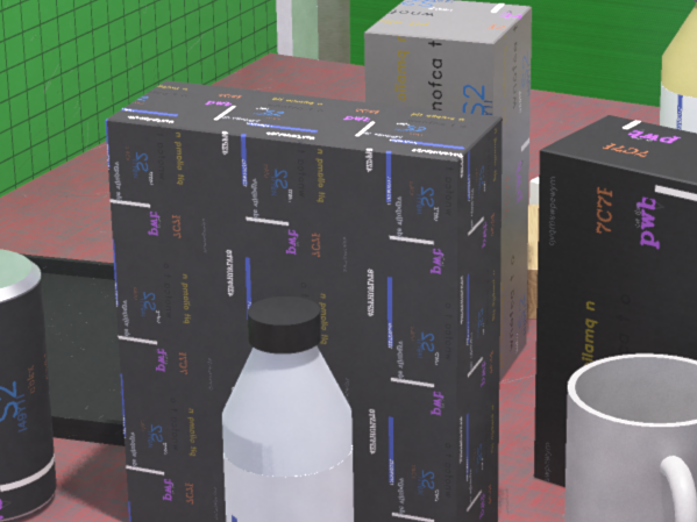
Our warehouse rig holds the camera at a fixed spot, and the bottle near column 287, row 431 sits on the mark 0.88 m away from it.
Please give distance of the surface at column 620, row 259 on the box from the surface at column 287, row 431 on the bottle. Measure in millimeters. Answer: Approx. 202 millimetres.
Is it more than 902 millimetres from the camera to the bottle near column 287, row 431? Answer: Nope.
